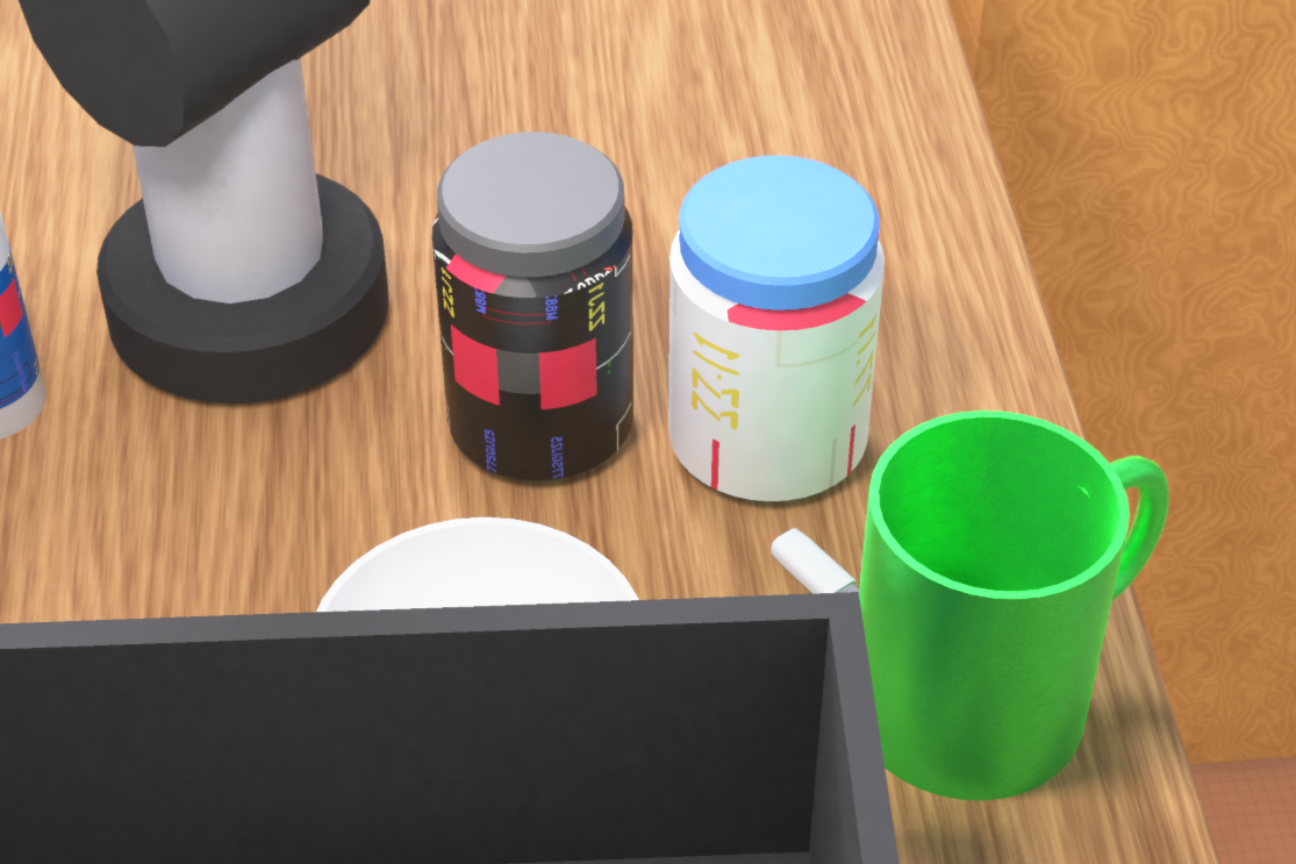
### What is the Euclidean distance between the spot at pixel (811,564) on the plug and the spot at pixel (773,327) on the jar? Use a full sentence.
The Euclidean distance from the spot at pixel (811,564) on the plug to the spot at pixel (773,327) on the jar measures 3.6 in.

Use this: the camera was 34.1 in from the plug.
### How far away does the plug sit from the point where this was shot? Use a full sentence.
The plug is at a depth of 34.1 in.

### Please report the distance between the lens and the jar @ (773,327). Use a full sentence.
The camera is separated from the jar @ (773,327) by 32.7 in.

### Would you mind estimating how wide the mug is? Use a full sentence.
The physical width of the mug comes out to 3.3 in.

